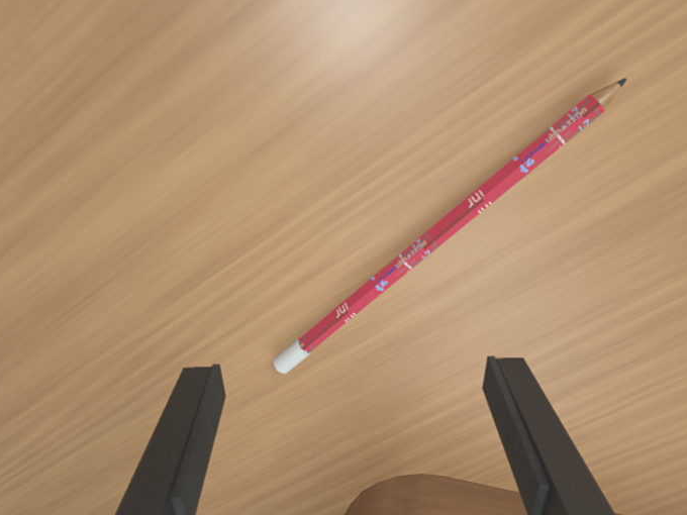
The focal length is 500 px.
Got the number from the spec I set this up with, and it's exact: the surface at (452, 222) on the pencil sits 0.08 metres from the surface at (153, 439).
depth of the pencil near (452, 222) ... 0.12 metres.
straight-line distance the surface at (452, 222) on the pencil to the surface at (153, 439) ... 0.08 metres.
